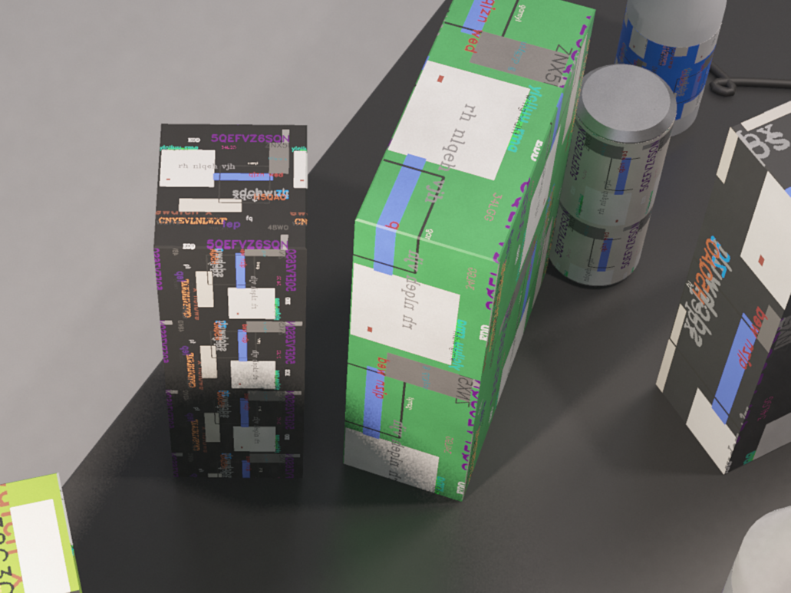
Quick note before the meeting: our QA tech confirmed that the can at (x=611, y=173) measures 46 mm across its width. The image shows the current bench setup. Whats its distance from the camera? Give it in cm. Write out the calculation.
True span ≈ 4.6 cm, as given
Edges: (566, 167), (658, 184)
Apparent span = √((658 − 566)² + (184 − 167)²) = 94 px
Focal length ≈ 1960 px
Depth = focal length × true span / apparent span = 1960 × 4.6 / 94 = 95.9 cm
